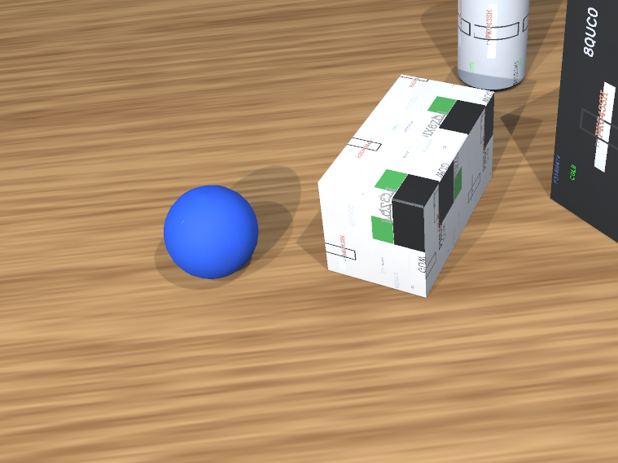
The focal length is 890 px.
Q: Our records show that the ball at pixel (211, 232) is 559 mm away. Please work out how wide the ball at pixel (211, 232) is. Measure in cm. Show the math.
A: Distance from the camera: about 55.9 cm, as given
Edges: (164, 231), (257, 231)
Size in pixels = 257 - 164 = 93 px
True size = distance from the camera * size in pixels / focal length = 55.9 * 93 / 890 = 5.8 cm
